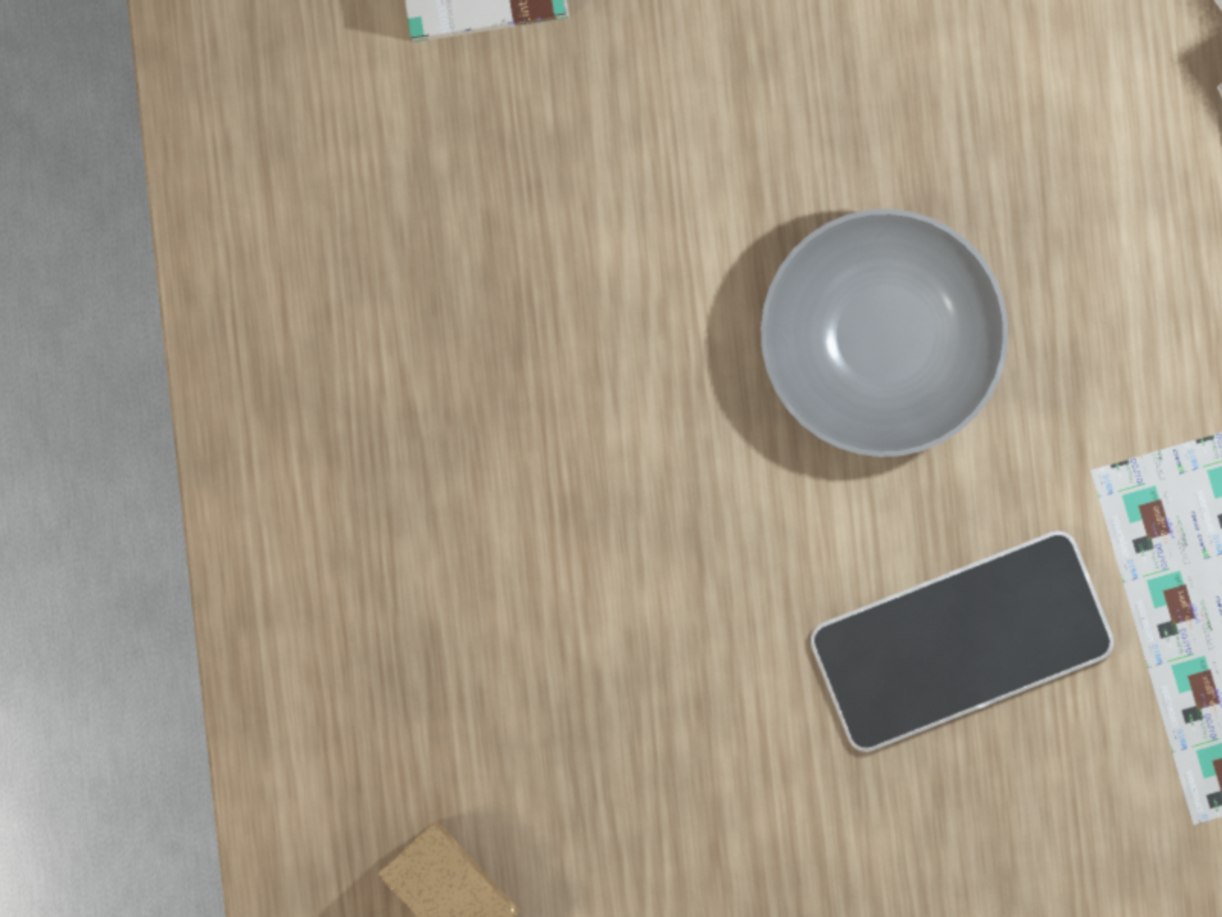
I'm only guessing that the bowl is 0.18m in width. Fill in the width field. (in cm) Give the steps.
Depth: about 446.1 cm
Opposite edges: (761, 333), (1007, 333)
Size in the image = 1007 - 761 = 246 px
Focal length: about 7910 px
Real size = depth * size in the image / focal length = 446.1 * 246 / 7910 = 13.9 cm
